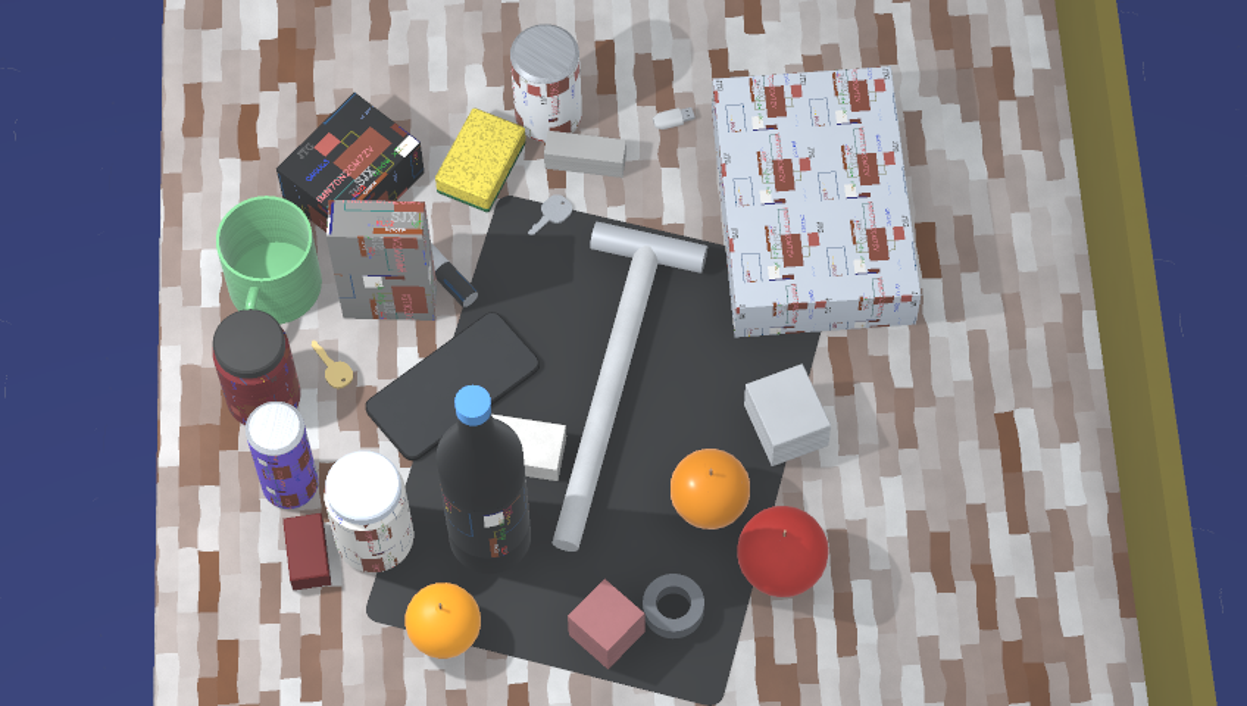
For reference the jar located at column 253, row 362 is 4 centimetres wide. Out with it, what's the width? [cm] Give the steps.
Real size = 4.0 cm (given)
There's nothing to calculate: the width is 4.0 cm.
